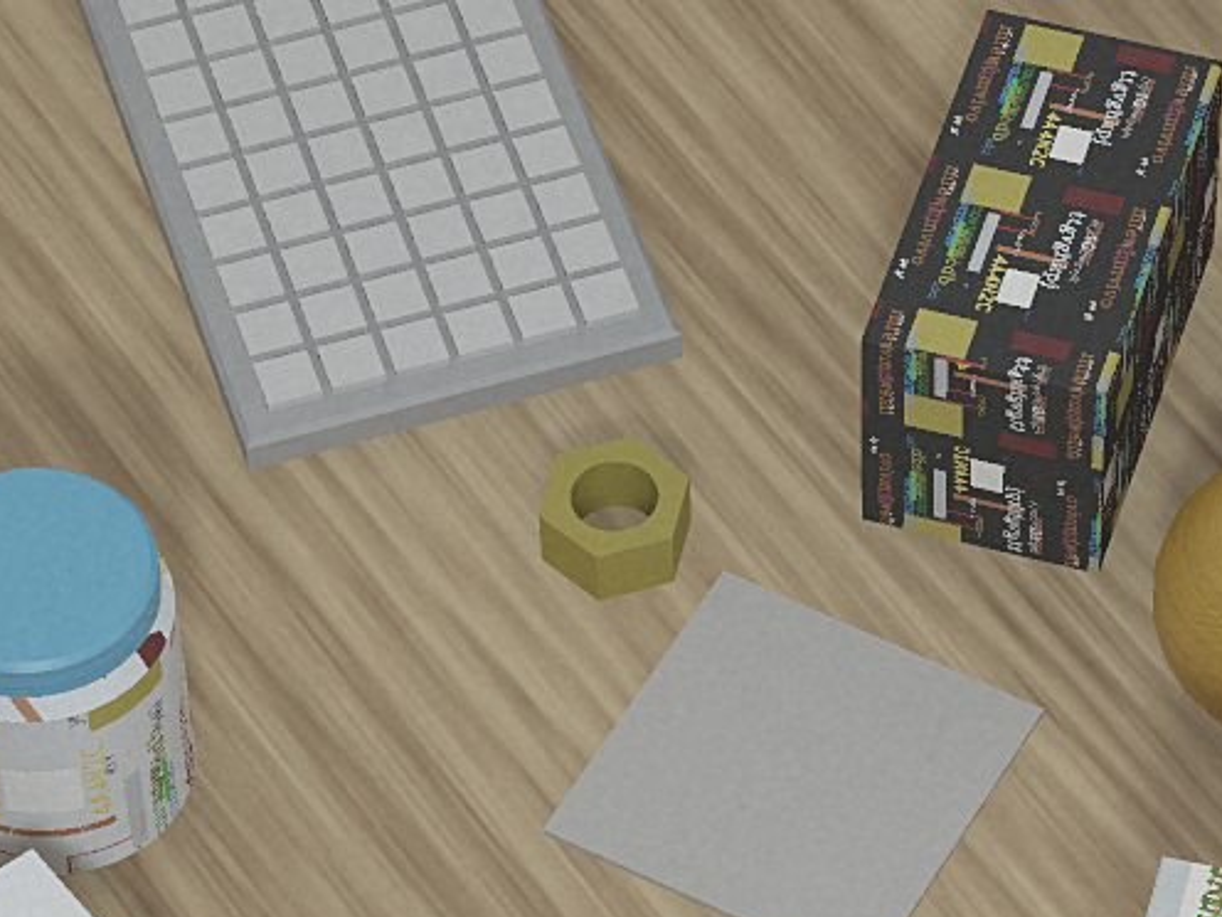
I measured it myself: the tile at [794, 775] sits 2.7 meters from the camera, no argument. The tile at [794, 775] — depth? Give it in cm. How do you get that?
Depth ≈ 270.0 cm (from the question)
Answer: 270.0 cm
